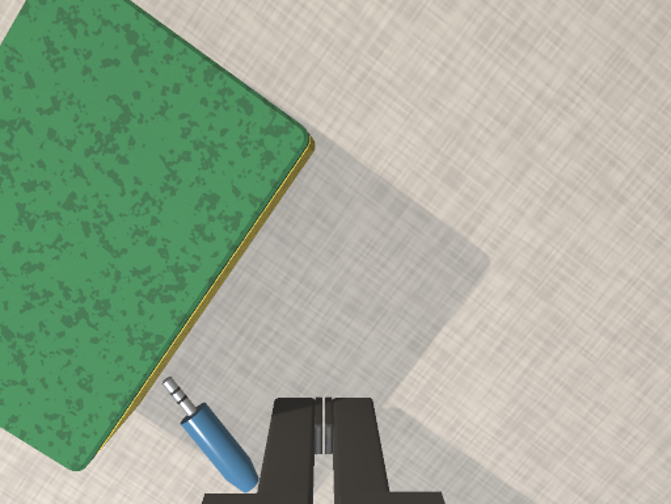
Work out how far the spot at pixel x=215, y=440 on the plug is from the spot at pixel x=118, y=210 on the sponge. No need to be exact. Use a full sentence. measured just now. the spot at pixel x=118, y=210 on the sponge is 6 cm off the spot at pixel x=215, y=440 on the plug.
The Euclidean distance from the spot at pixel x=215, y=440 on the plug to the spot at pixel x=118, y=210 on the sponge measures 6 cm.

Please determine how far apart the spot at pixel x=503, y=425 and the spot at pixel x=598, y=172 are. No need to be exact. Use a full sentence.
The vector from the spot at pixel x=503, y=425 to the spot at pixel x=598, y=172 has a length of 6 cm.

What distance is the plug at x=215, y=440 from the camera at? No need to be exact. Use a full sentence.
Relative to the camera, the plug at x=215, y=440 sits at a depth of 12 cm.

